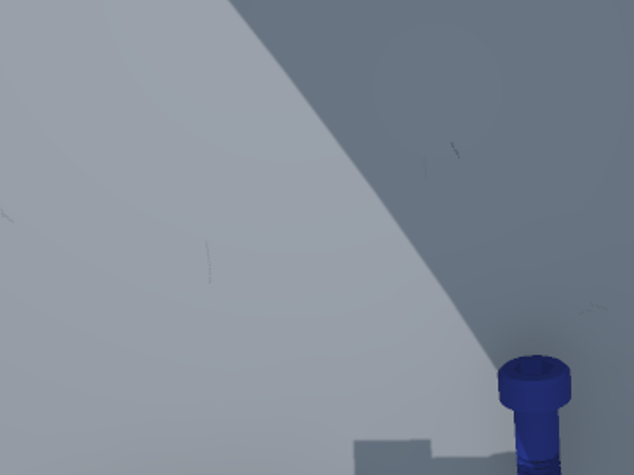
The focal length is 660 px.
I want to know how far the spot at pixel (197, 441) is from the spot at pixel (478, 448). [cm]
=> approximately 7.6 centimetres
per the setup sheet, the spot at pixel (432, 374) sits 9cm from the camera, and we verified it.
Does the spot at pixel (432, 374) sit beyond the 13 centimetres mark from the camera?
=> no
